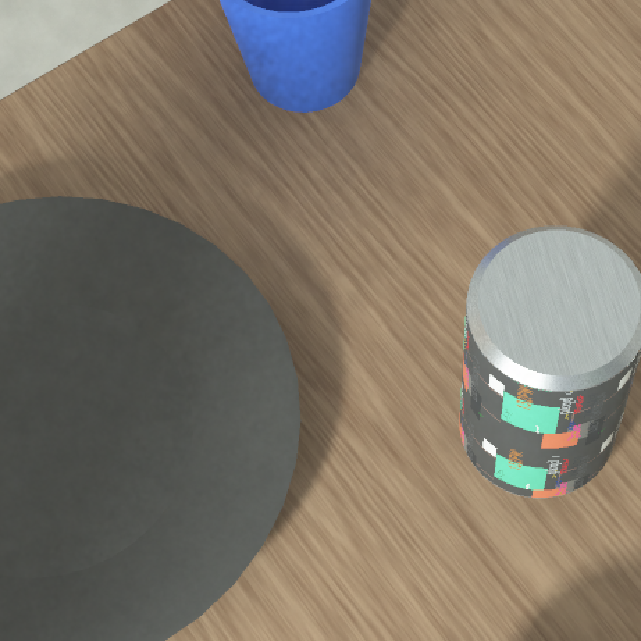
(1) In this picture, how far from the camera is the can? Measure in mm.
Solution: approx. 578 mm
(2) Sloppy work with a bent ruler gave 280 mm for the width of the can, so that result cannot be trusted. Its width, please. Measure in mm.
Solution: approx. 65 mm
